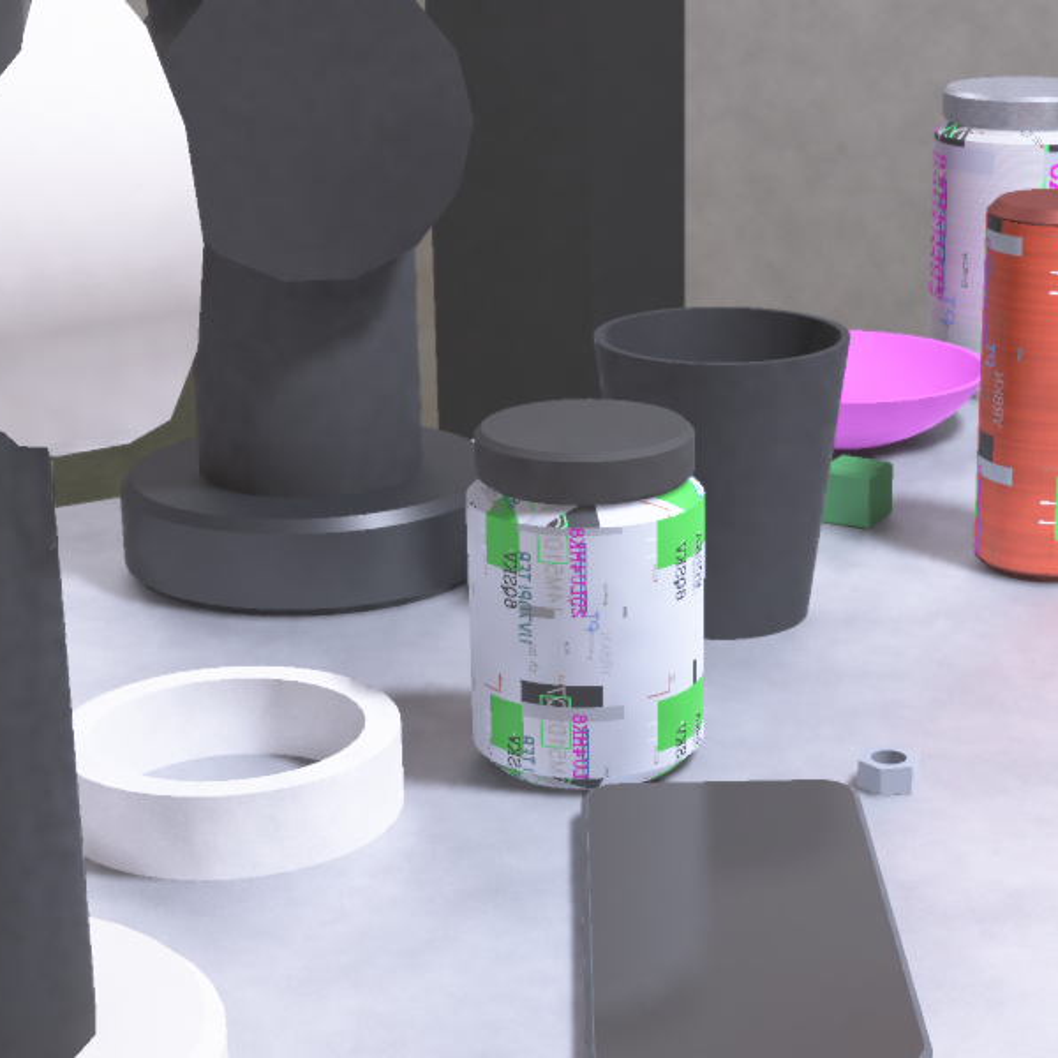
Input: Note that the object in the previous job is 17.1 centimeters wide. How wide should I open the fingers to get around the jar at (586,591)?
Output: Probably around 6.6 centimeters.
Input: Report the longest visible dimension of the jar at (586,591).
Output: I'd say 11.4 centimeters.
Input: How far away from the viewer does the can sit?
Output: Approximately 84.6 centimeters.
